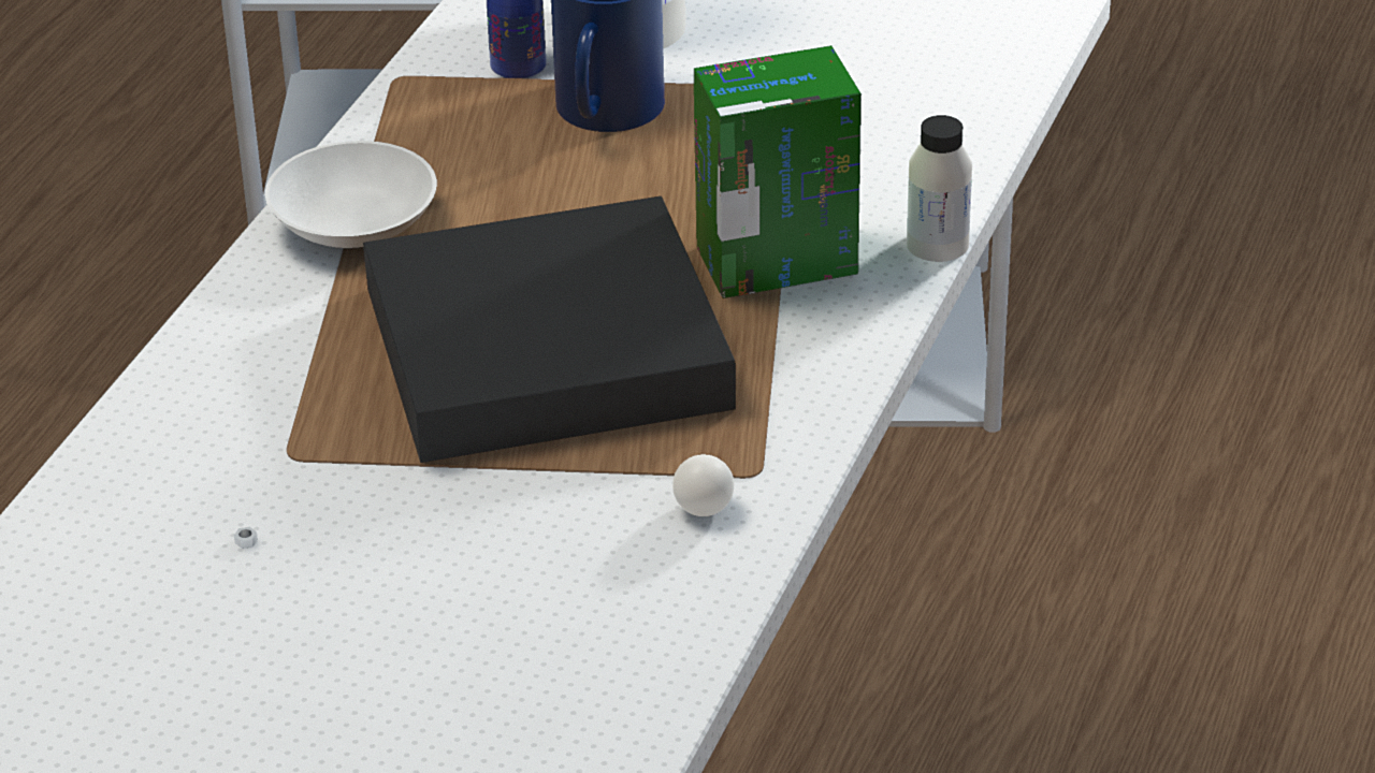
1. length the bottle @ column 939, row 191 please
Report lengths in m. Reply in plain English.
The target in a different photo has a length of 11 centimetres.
The longest visible dimension of the bottle @ column 939, row 191 is 0.11 meters.
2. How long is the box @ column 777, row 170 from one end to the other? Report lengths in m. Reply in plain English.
The longest visible dimension of the box @ column 777, row 170 is 0.17 meters.
